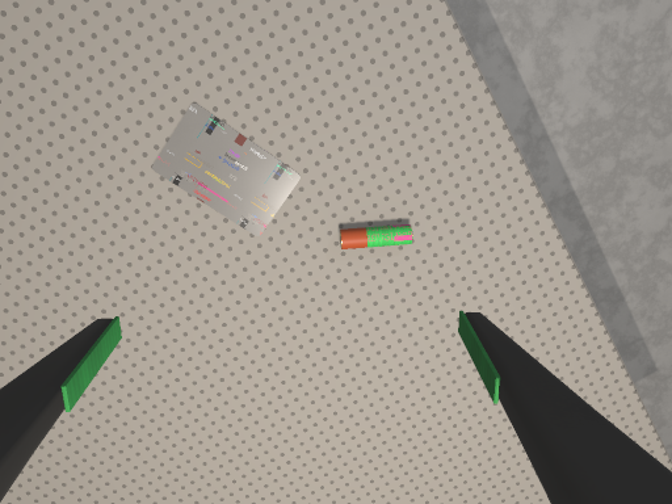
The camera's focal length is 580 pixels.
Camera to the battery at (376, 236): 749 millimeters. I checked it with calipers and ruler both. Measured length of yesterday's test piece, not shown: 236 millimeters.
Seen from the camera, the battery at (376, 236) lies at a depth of 749 millimeters.
